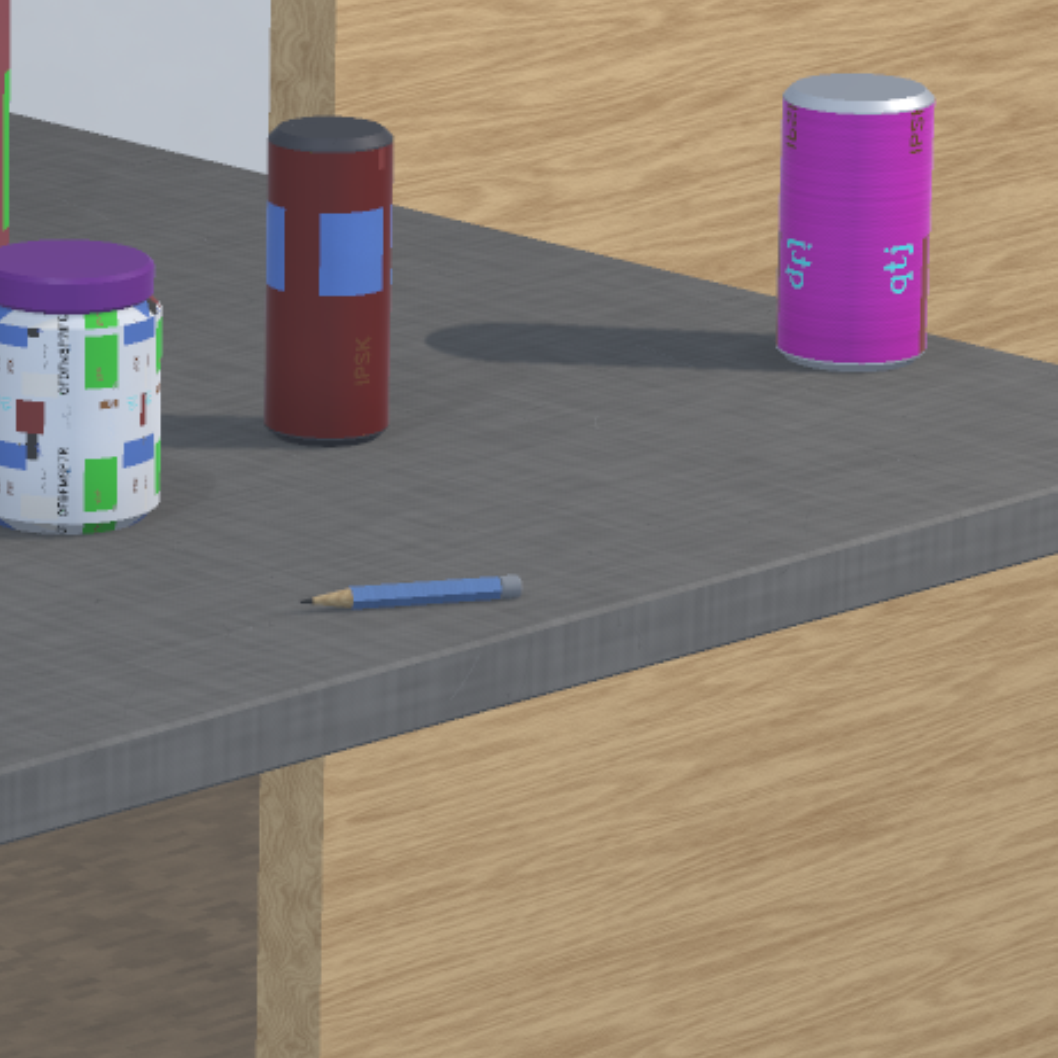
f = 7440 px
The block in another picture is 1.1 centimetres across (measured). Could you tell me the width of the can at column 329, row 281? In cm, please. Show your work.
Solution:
Depth: about 314.7 cm
Opposite edges: (267, 281), (389, 283)
Apparent size = sqrt((389 - 267)^2 + (283 - 281)^2) = 122 px
Actual size = depth * apparent size / focal length = 314.7 * 122 / 7440 = 5.2 cm
